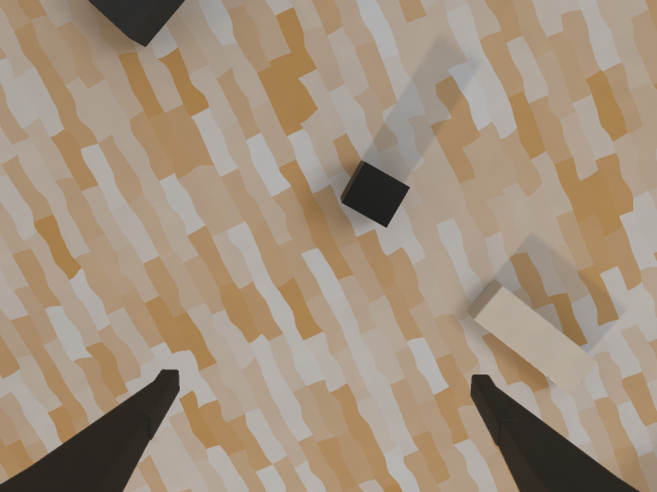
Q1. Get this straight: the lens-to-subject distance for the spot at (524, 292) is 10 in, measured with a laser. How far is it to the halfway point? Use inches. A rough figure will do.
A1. It works out to 5 in.

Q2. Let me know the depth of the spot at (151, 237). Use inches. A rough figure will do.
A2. 10 in.

